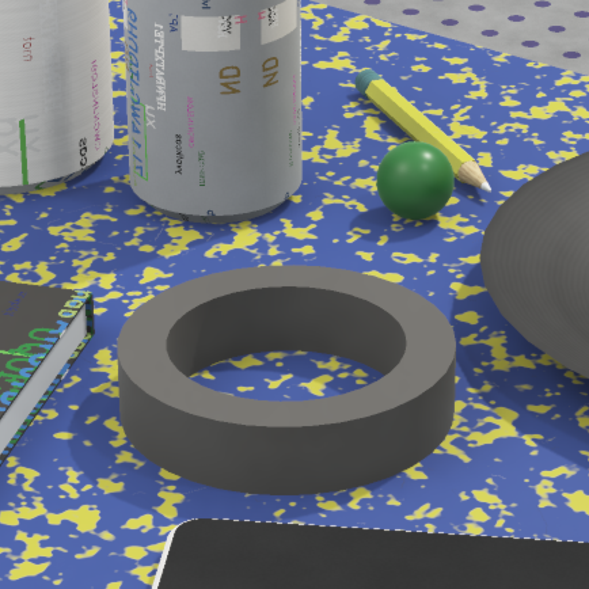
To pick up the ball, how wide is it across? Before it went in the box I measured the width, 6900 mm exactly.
It looks closer to 27 mm, so I'd double-check that 6900 mm.
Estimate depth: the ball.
It's 996 mm away.
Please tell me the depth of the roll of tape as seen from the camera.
That's 838 mm.
